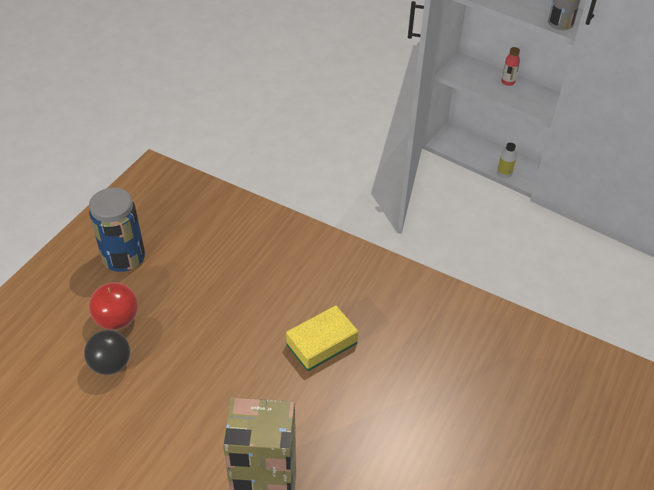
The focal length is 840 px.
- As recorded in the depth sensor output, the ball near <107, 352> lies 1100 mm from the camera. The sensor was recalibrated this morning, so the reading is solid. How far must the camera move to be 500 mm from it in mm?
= 600
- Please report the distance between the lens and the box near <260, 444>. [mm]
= 881
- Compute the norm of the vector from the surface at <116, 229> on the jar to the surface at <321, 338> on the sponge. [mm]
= 329
